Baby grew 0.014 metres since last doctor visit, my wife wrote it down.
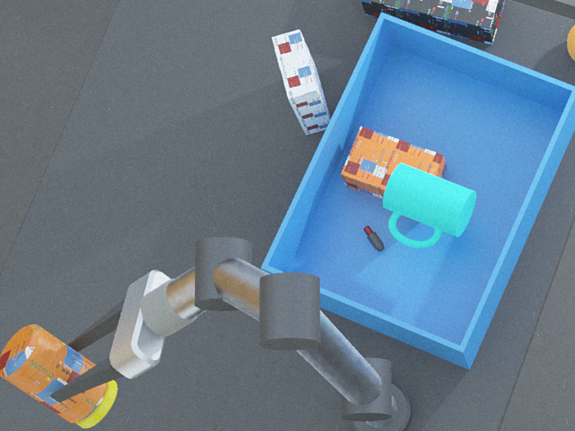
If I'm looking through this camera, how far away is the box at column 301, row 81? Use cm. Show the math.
Actual size ≈ 4.7 cm
Endpoints: (285, 87), (318, 77)
Size in pixels = √((318 - 285)² + (87 - 77)²) = 34 px
Focal length ≈ 1990 px
Distance = focal length · actual size / size in pixels = 1990 · 4.7 / 34 = 275.1 cm
